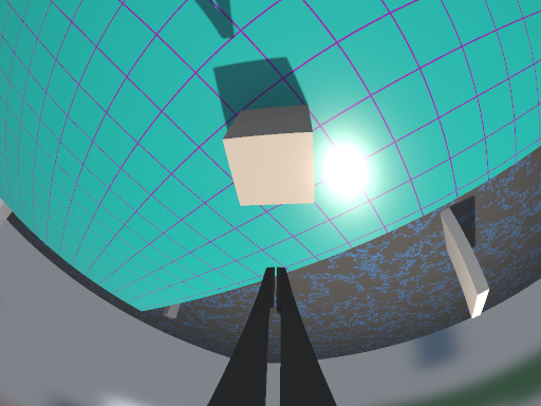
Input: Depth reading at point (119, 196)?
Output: about 0.27 m
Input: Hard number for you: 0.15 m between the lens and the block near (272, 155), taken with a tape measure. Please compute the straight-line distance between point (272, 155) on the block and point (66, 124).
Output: about 0.27 m
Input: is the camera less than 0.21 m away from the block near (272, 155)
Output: yes
